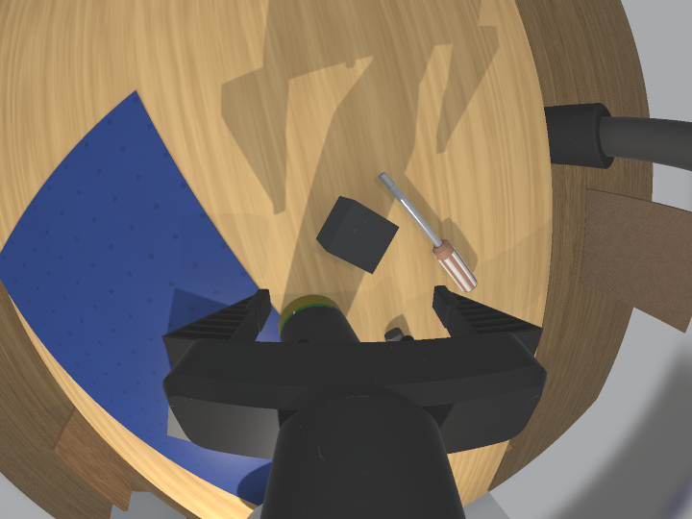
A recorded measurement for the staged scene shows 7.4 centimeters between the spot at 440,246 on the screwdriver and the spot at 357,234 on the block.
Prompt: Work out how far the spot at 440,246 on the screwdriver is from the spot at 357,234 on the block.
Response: 7.4 centimeters.

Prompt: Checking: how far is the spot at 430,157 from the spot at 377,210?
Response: About 5.5 centimeters.

